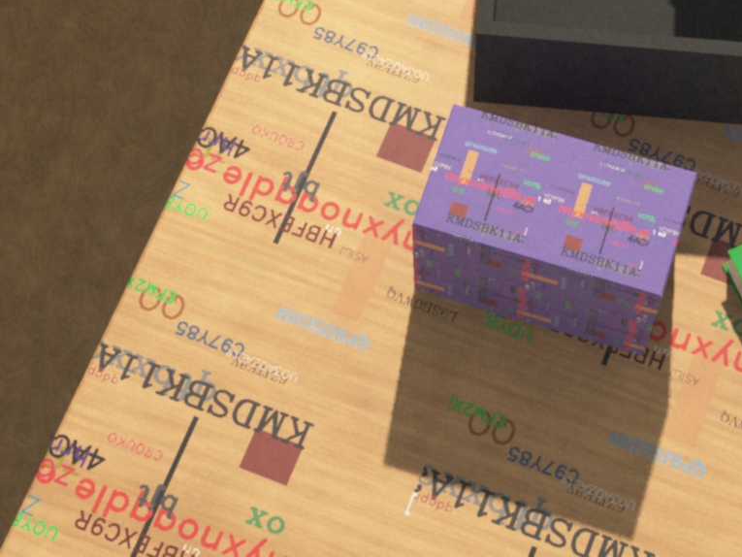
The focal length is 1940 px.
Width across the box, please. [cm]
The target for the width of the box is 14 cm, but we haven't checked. 11.5 cm.
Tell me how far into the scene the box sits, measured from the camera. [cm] 86.7 cm.
